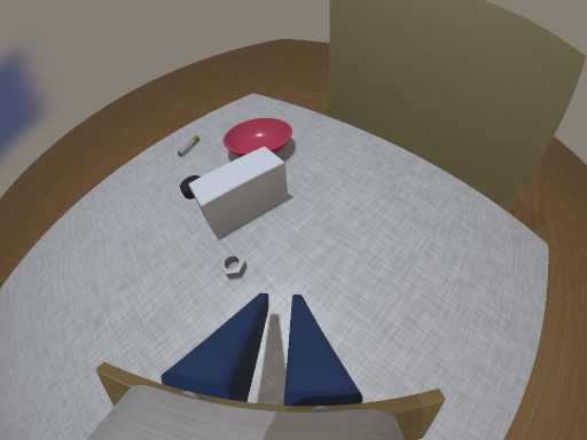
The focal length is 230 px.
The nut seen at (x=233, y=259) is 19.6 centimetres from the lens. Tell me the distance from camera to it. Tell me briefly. Depth: 19.6 centimetres.
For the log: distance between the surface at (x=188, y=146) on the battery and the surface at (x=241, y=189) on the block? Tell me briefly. Straight line: 18.1 centimetres.
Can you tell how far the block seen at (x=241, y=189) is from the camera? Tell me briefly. The depth is 19.4 centimetres.
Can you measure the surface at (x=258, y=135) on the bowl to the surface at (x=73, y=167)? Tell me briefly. I get 258.4 centimetres.
